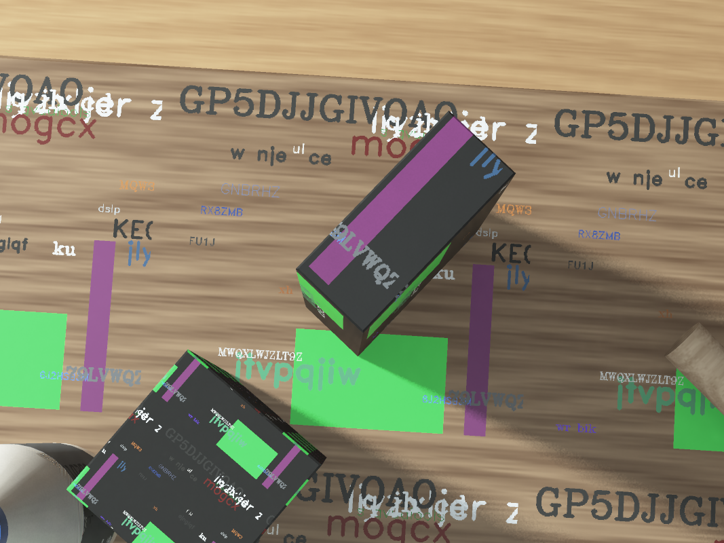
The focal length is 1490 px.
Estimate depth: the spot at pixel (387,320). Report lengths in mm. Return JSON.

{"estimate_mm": 704}

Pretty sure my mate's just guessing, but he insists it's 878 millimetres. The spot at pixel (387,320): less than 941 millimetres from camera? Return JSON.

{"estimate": true}

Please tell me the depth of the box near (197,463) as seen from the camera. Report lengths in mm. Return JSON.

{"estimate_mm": 561}

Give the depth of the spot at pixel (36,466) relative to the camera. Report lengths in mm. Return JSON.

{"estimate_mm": 625}

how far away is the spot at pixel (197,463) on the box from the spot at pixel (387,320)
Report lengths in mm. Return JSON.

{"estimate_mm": 169}

